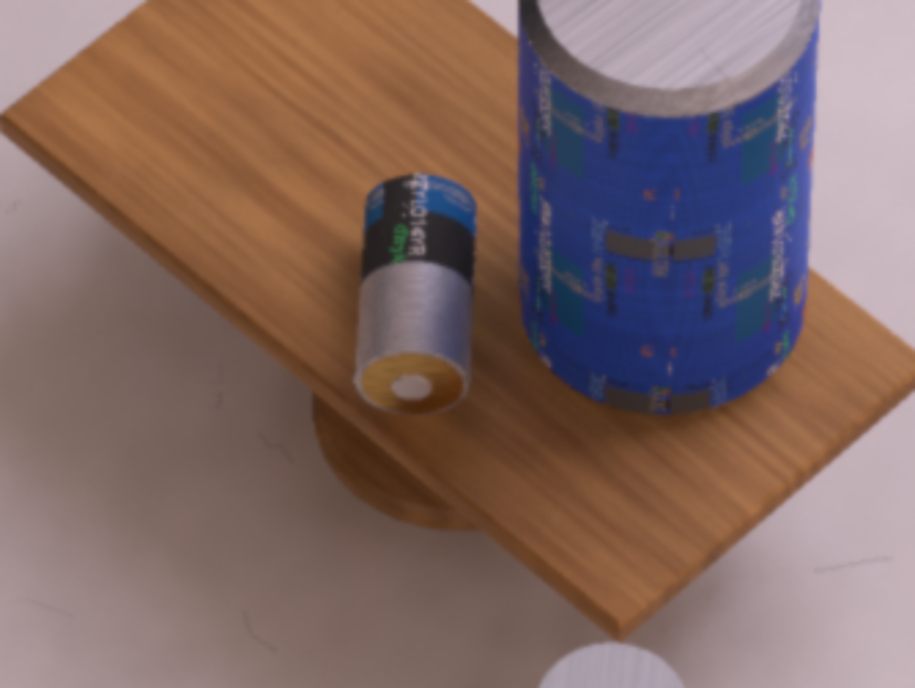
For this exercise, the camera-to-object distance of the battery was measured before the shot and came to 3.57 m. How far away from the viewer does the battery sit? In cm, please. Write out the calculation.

Depth ≈ 357.0 cm (your figure)
There's nothing to calculate: the depth is 357.0 cm.
